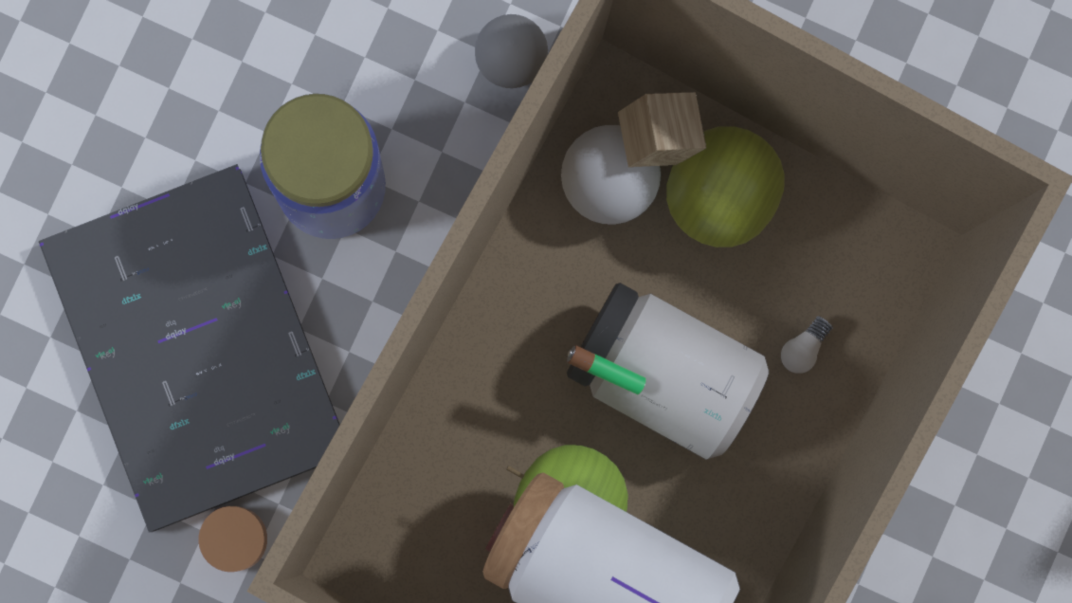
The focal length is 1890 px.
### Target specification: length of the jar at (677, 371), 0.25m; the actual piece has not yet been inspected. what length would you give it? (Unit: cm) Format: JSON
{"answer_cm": 9.8}

